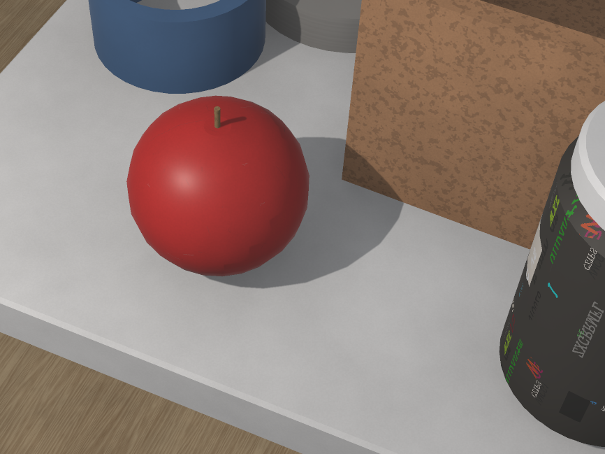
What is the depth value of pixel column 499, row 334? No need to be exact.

19 inches

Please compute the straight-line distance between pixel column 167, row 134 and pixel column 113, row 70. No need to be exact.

5 inches

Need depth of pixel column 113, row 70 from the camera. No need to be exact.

22 inches

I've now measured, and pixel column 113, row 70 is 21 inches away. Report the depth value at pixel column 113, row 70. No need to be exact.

21 inches

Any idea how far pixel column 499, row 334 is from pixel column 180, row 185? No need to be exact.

6 inches

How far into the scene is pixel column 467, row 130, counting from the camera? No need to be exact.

17 inches

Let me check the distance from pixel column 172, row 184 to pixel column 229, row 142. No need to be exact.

1 inch

